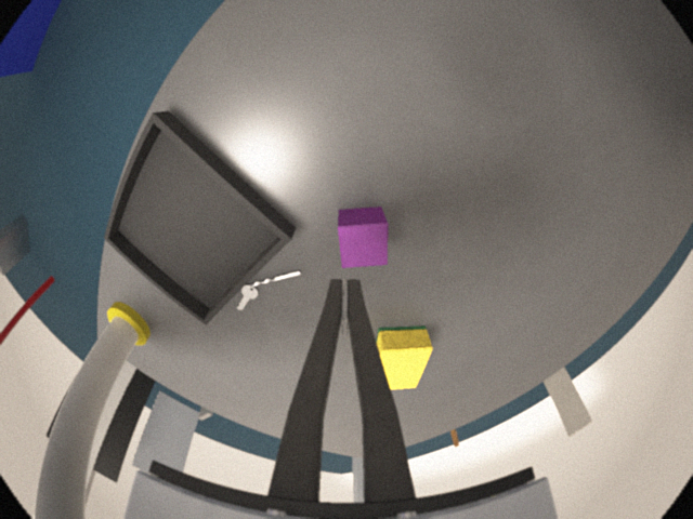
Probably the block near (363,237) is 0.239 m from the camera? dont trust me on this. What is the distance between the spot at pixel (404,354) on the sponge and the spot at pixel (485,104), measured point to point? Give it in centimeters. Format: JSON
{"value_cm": 28.3}
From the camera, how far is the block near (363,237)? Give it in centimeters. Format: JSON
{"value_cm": 20.2}
